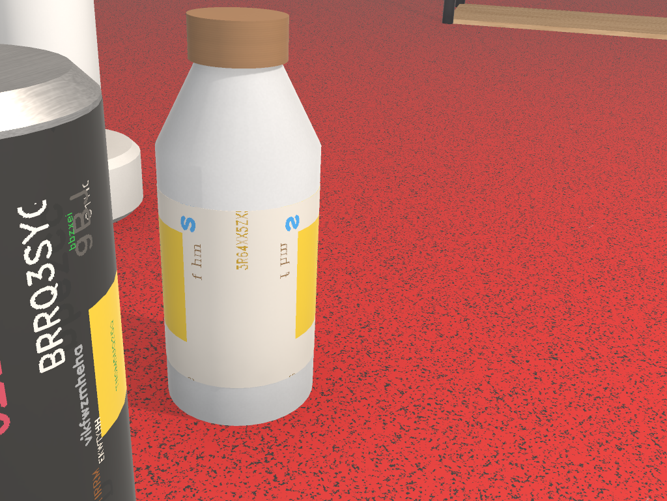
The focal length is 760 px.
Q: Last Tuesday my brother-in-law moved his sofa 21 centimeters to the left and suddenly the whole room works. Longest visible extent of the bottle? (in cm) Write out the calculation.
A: Depth ≈ 24.1 cm
Edges: (238, 7), (238, 425)
Apparent size = 425 − 7 = 418 px
Actual size = depth × apparent size ÷ focal length = 24.1 × 418 ÷ 760 = 13.3 cm
